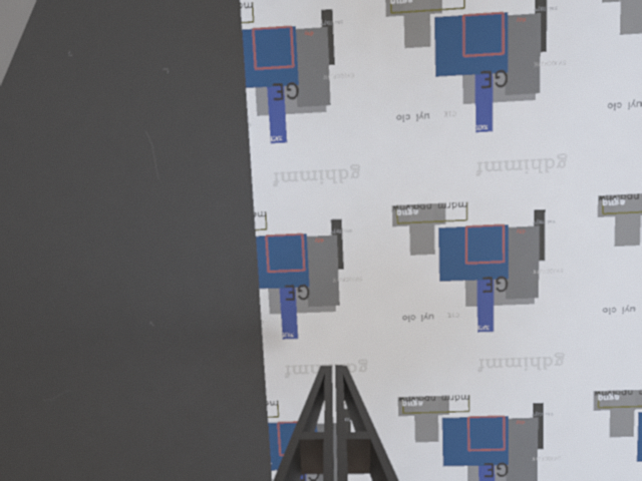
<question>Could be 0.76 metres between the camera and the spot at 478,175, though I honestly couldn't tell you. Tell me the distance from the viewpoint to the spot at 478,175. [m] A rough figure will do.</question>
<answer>0.15 metres</answer>
